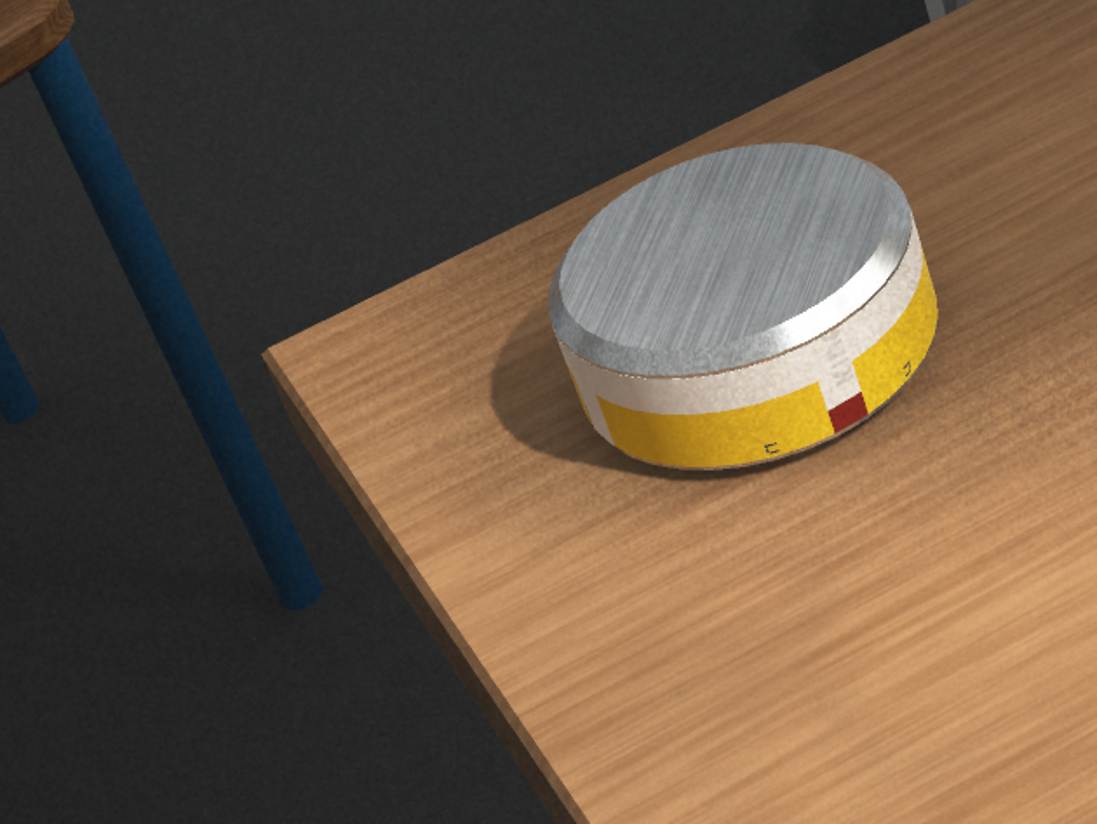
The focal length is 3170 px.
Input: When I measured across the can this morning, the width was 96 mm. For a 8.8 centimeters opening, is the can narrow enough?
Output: no
